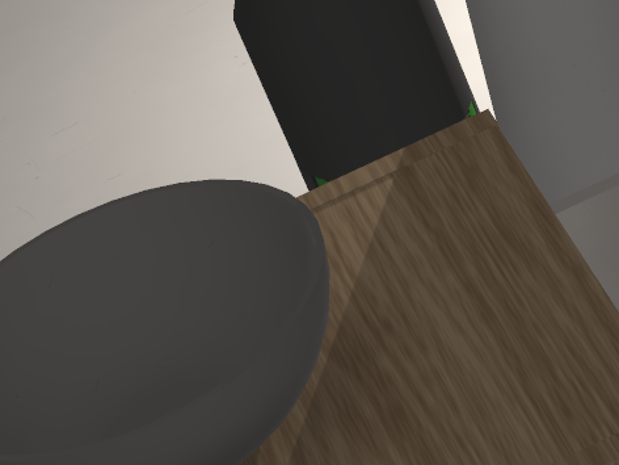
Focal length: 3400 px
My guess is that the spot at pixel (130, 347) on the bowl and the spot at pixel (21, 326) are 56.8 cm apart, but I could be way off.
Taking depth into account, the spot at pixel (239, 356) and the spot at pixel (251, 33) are 33.8 cm apart.
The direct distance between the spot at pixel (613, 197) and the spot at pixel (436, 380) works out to 16.3 cm.
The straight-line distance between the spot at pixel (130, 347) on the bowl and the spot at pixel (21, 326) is 4 cm.
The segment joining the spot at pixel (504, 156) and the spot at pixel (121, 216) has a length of 14.7 cm.
